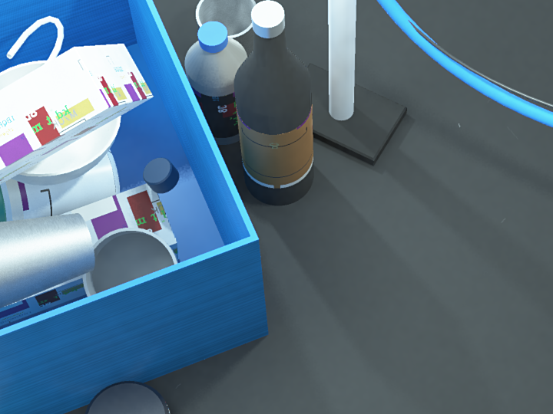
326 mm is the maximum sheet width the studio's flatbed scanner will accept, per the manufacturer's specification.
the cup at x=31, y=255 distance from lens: 1278 mm
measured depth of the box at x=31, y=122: 1193 mm
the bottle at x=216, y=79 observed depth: 1469 mm
